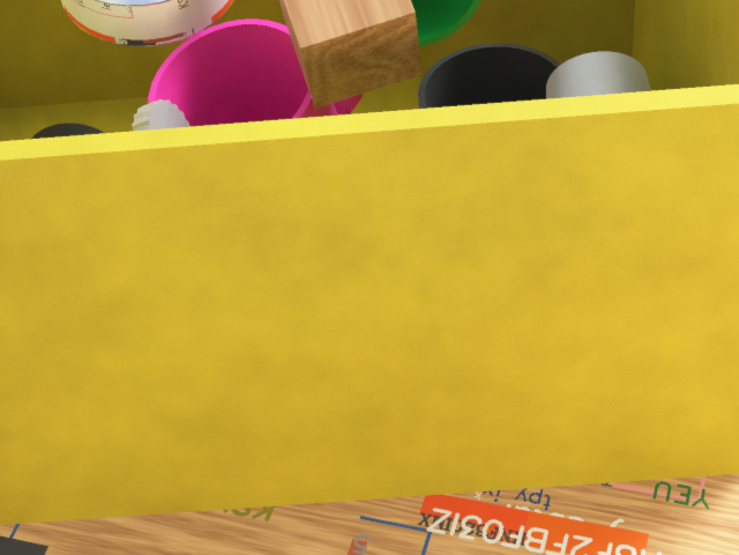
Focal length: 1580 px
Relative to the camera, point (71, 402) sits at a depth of 658 mm.
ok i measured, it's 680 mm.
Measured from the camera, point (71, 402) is 680 mm away.
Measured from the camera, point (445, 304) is 642 mm away.
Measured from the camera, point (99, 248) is 612 mm away.
